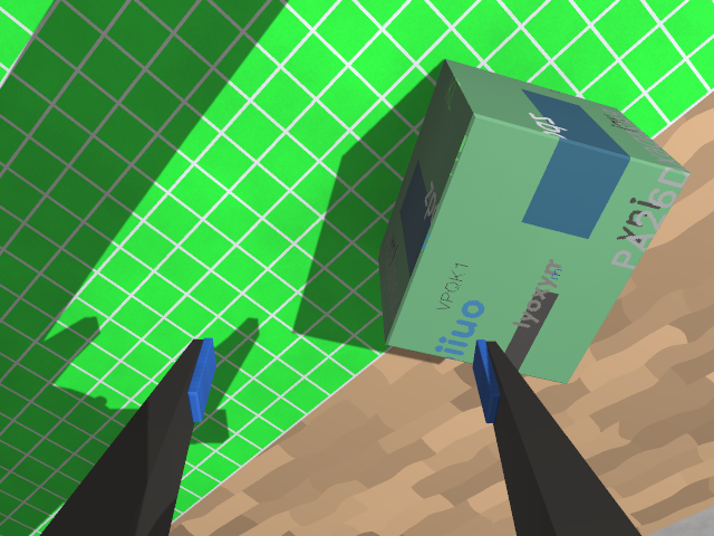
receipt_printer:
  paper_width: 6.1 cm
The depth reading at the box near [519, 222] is 19.9 cm.
